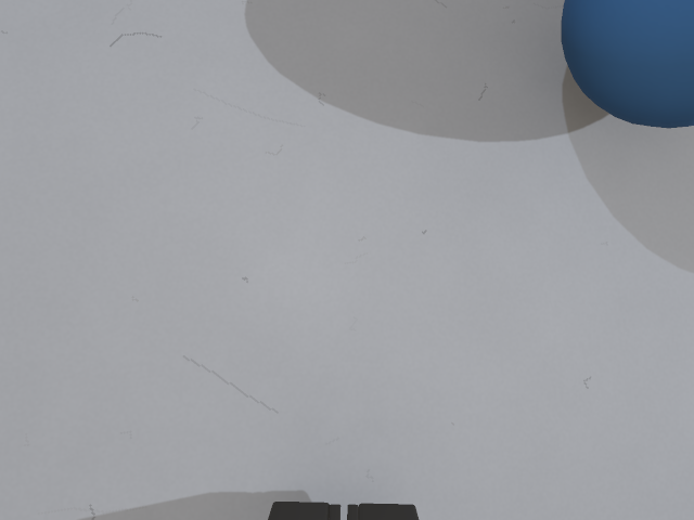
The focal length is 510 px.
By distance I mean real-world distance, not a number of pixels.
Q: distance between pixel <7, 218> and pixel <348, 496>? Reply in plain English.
Going straight from pixel <7, 218> to pixel <348, 496> covers 7.4 cm.
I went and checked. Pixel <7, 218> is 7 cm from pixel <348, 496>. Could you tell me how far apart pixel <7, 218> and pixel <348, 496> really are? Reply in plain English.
As the crow flies, pixel <7, 218> to pixel <348, 496> is 7 cm.
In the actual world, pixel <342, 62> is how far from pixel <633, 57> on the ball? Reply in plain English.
Pixel <633, 57> on the ball and pixel <342, 62> are 4.7 cm apart.
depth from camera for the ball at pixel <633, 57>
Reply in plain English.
Along the camera's viewing axis, the ball at pixel <633, 57> is 7.5 cm out.
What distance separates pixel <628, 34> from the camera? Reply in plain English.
The depth of pixel <628, 34> is 7.4 cm.
